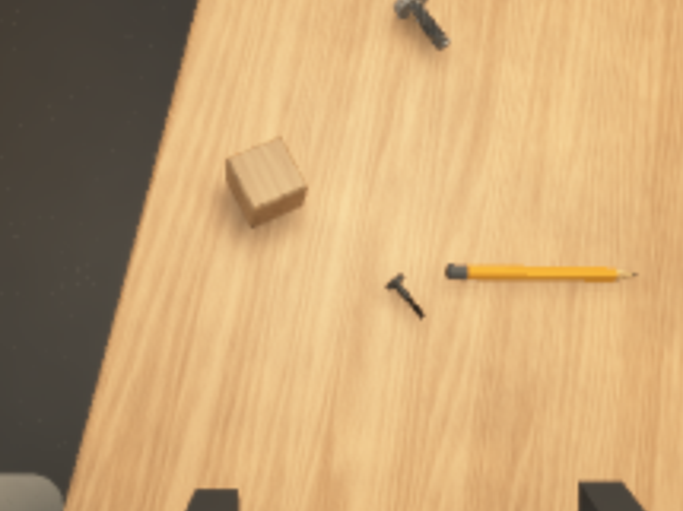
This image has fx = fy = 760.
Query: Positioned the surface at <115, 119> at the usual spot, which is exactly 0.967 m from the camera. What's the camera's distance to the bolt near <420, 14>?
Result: 0.312 m.
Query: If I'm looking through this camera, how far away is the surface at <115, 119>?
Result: 0.967 m, as you mentioned.
